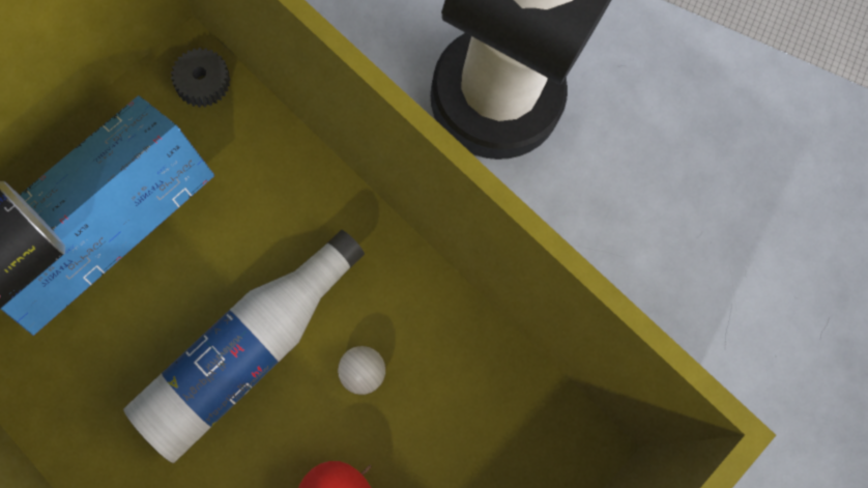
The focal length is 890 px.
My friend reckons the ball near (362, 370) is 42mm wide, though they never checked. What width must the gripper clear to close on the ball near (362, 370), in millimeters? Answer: Probably around 38mm.
